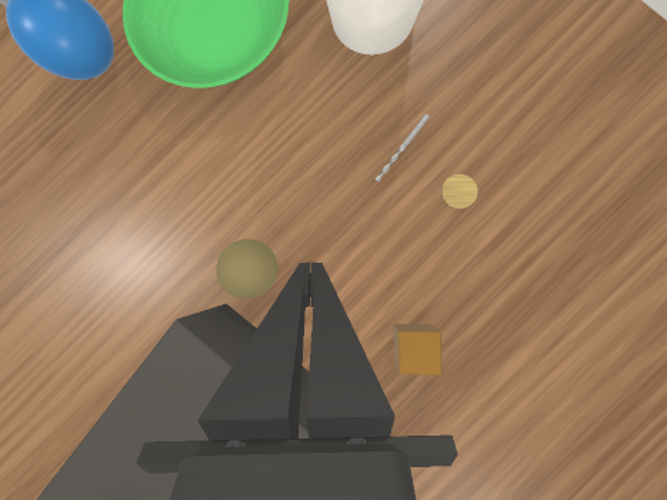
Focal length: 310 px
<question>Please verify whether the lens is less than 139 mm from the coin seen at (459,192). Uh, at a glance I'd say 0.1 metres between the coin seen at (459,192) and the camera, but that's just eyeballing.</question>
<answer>No.</answer>
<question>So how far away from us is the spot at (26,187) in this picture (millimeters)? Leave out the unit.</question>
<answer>244</answer>
